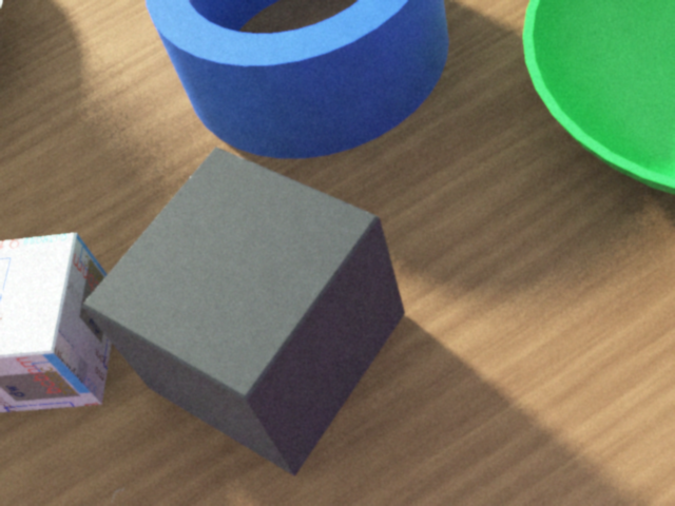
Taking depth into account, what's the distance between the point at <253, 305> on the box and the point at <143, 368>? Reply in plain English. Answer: Straight-line distance, the point at <253, 305> on the box to the point at <143, 368>: 5.2 centimetres.
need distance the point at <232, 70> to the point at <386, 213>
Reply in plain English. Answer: Between the point at <232, 70> and the point at <386, 213>, the distance is 7 centimetres.
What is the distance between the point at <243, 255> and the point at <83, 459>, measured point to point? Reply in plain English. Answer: The straight-line distance between the point at <243, 255> and the point at <83, 459> is 9 centimetres.
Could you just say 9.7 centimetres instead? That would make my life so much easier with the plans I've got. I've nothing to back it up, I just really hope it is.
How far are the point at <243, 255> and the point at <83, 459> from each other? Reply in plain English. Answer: From the point at <243, 255> to the point at <83, 459> it is 9 centimetres.
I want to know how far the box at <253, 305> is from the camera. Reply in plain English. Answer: The box at <253, 305> sits 24.8 centimetres from the camera.
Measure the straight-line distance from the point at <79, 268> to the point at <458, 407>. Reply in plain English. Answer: From the point at <79, 268> to the point at <458, 407> it is 12.4 centimetres.
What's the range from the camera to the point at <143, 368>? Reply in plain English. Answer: Relative to the camera, the point at <143, 368> sits at a depth of 28 centimetres.
